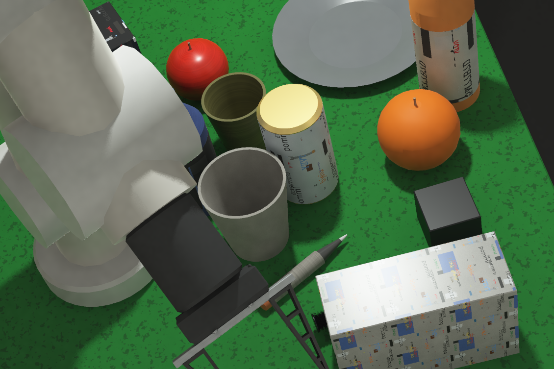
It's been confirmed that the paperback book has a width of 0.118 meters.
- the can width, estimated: 0.061 meters
